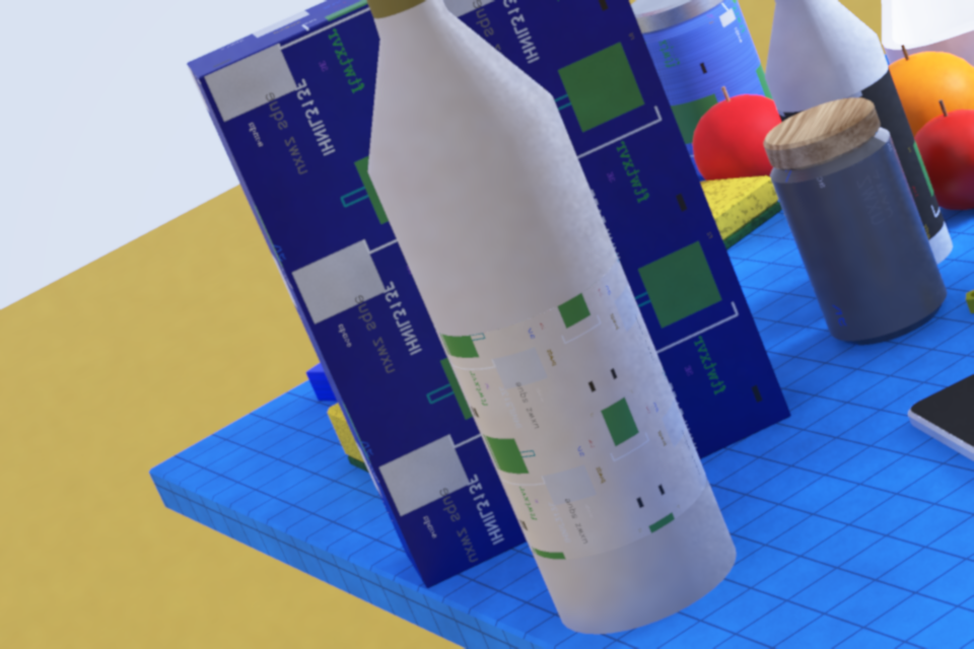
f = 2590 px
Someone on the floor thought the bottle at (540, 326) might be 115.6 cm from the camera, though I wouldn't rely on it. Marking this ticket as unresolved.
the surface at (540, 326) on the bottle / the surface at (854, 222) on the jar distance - 28.3 cm
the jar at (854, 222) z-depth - 134.6 cm
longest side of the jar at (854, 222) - 13.1 cm
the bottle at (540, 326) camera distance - 112.4 cm
